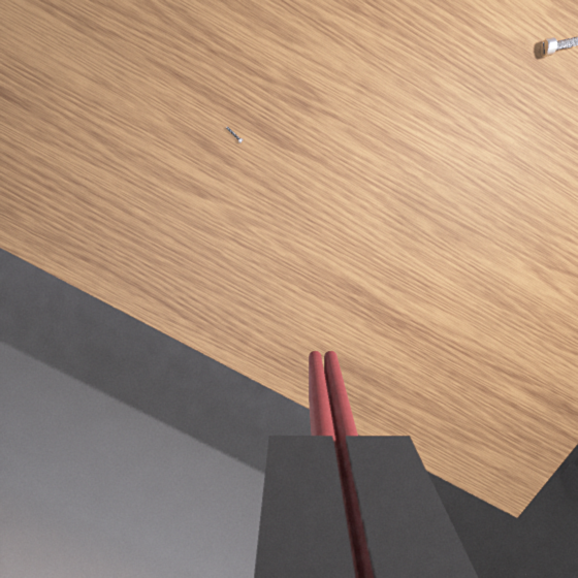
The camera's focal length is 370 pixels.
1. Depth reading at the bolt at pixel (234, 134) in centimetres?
37.9 cm
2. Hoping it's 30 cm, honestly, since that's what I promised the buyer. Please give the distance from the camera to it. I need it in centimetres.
37.9 cm
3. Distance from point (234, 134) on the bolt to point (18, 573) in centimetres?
51.8 cm
